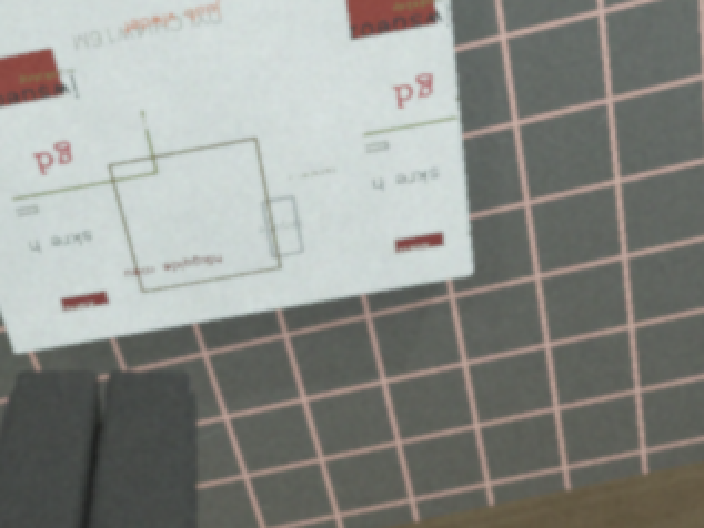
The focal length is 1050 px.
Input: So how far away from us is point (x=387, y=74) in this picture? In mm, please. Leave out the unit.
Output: 305
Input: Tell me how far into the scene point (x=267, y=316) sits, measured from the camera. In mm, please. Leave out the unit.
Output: 367
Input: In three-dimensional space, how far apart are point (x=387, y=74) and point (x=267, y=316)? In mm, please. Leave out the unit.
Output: 104
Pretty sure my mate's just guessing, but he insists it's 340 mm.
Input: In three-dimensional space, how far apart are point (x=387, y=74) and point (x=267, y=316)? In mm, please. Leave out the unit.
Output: 104
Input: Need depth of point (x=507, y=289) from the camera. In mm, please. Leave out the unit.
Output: 375
